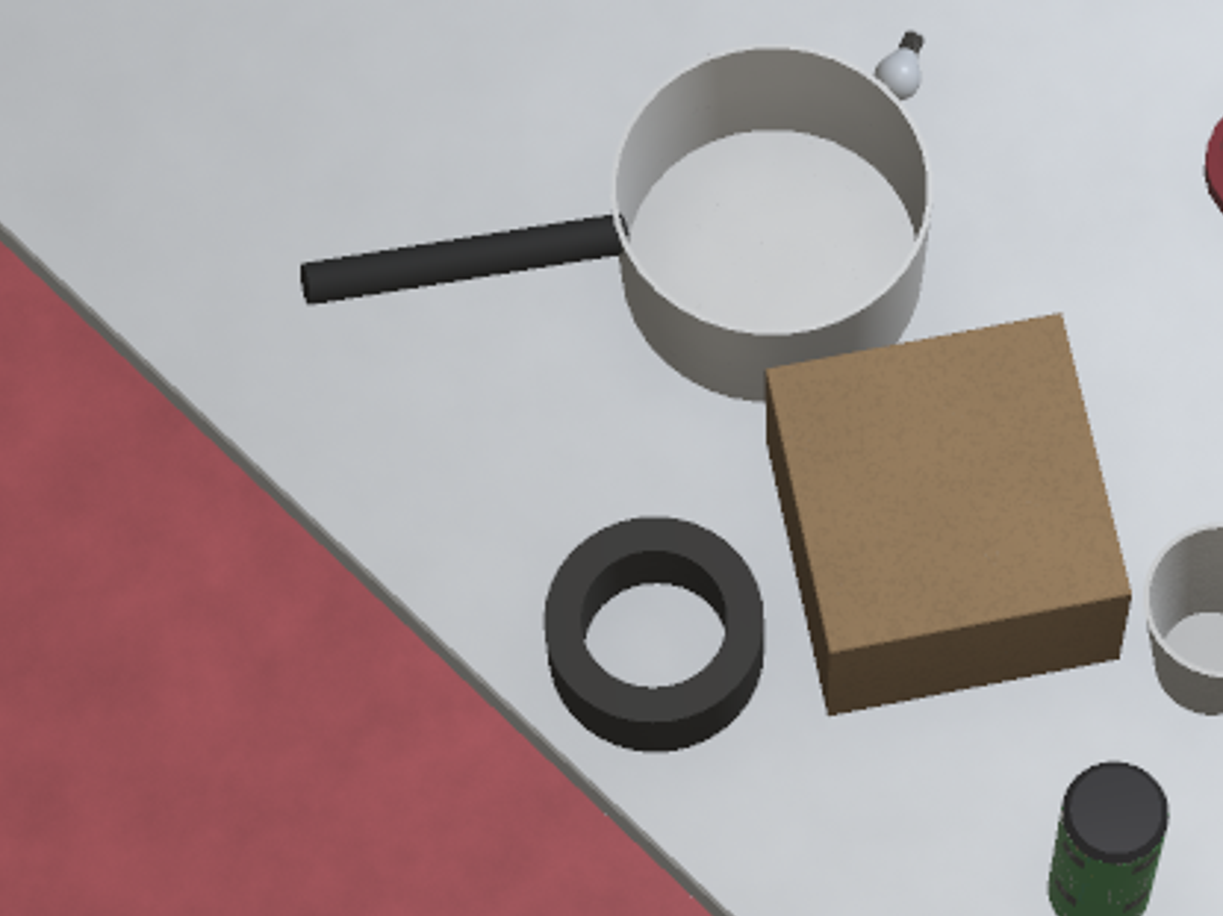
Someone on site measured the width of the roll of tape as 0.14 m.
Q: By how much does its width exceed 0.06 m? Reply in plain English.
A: That would be 0.08 m.
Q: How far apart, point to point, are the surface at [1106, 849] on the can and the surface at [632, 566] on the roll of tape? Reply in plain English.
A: Straight line: 0.4 m.
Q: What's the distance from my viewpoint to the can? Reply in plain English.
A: That's 2.83 m.
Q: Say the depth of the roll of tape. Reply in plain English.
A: The camera is 3.03 m from the roll of tape.
